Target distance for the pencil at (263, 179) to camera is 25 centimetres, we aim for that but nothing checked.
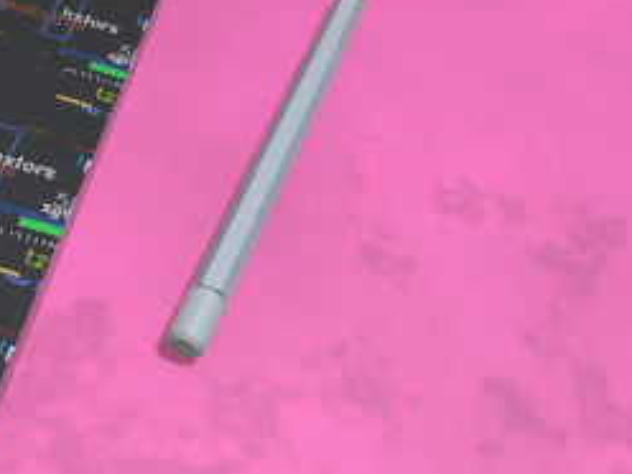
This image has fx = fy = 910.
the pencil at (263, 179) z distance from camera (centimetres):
21
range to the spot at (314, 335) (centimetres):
20
